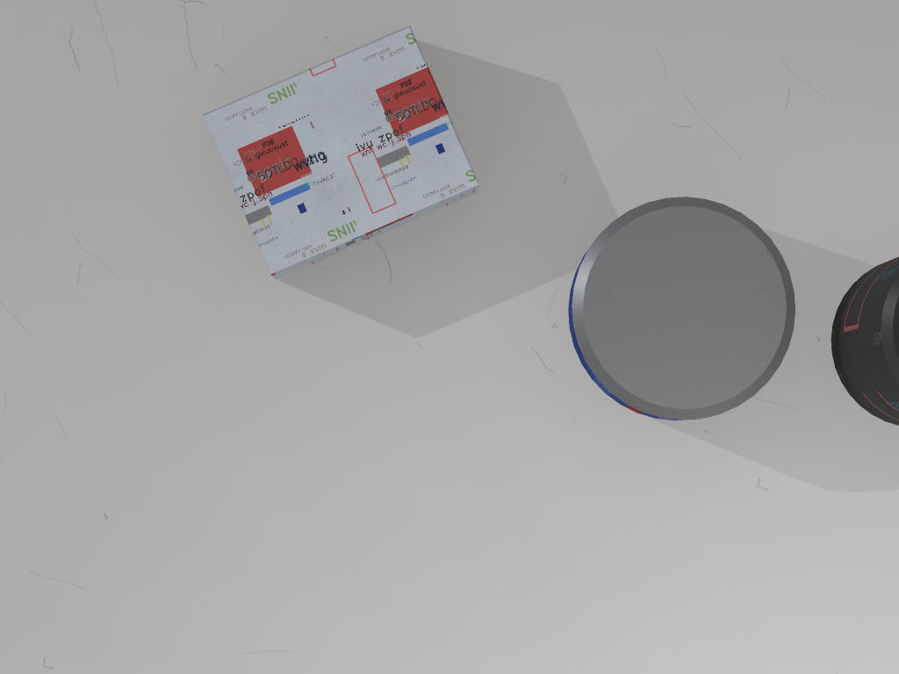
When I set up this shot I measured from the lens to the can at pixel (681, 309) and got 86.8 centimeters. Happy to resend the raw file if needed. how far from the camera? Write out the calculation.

Distance from the camera ≈ 86.8 cm (given)
No estimate is needed, so the answer is 86.8 cm.
